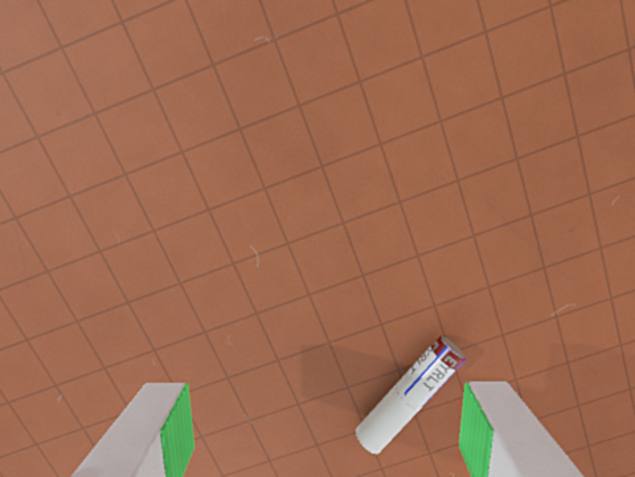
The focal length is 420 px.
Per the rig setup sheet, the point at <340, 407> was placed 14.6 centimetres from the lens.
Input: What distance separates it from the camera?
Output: 14.6 centimetres.
